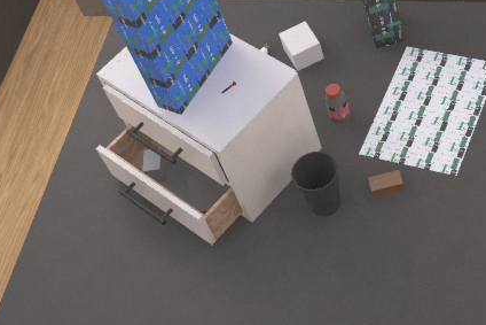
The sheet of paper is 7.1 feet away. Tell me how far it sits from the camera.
7.1 feet.
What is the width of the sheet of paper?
0.7 feet.
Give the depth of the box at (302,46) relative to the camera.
7.4 feet.
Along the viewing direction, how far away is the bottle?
7 feet.
